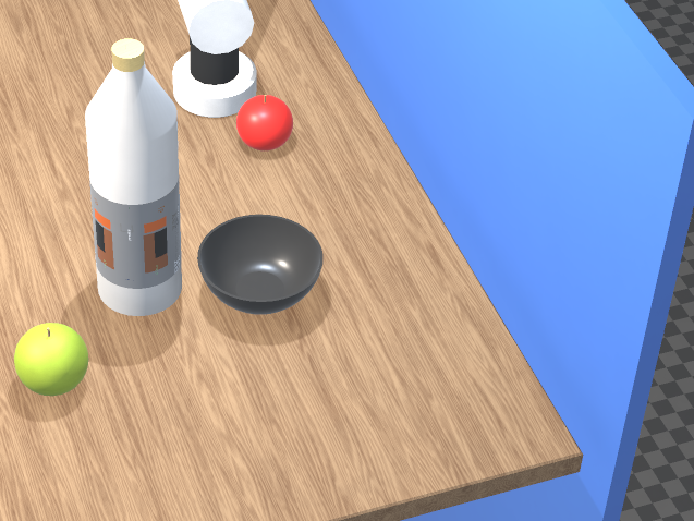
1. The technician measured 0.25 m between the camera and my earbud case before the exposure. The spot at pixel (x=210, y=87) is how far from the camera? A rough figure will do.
Around 2.1 m
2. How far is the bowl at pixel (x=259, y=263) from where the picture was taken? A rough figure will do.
Around 1.9 m
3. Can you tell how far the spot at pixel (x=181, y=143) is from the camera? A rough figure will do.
Around 2.1 m
